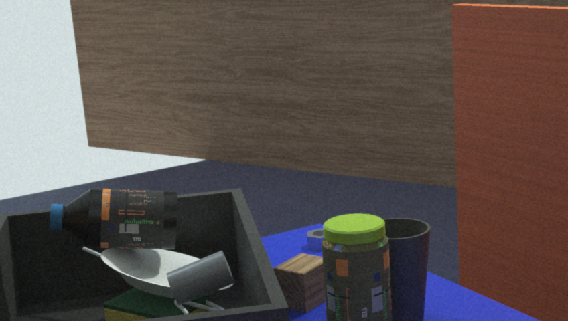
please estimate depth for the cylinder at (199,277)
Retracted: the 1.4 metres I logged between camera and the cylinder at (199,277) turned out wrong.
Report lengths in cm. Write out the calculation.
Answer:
Actual size ≈ 3.4 cm
Endpoints: (193, 262), (206, 293)
Apparent size = sqrt((206 - 193)^2 + (293 - 262)^2) = 34 px
Focal length ≈ 910 px
Distance = focal length * actual size / apparent size = 910 * 3.4 / 34 = 91.0 cm
